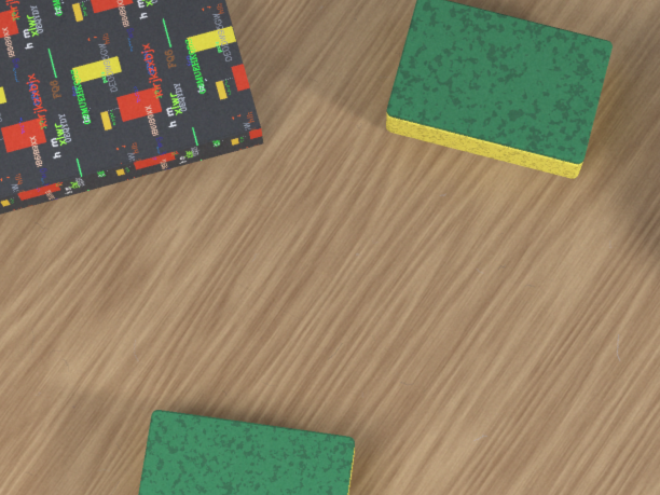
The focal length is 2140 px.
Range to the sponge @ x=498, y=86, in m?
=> 1.167 meters
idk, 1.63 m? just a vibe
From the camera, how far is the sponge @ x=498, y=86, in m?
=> 1.167 meters
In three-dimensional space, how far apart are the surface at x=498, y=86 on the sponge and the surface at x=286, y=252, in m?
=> 0.149 meters
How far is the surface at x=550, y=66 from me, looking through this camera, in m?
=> 1.169 meters
